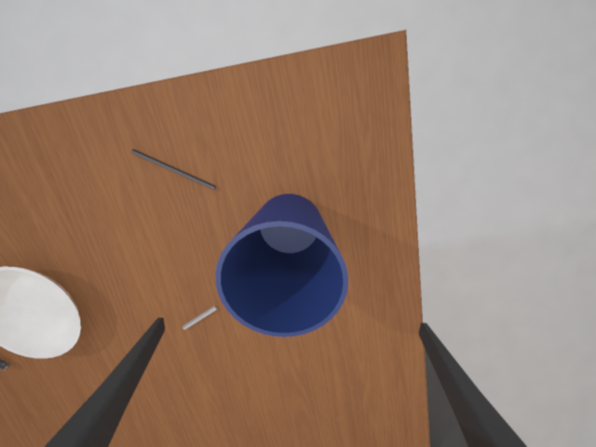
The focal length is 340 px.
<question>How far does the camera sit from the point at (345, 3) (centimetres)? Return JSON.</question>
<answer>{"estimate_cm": 103.2}</answer>
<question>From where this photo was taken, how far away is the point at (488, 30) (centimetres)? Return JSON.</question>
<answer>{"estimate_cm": 104.8}</answer>
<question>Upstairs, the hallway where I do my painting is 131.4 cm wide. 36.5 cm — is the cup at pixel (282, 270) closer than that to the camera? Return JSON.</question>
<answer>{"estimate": true}</answer>
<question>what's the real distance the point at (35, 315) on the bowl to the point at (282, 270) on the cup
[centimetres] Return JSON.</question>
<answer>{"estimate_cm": 24.8}</answer>
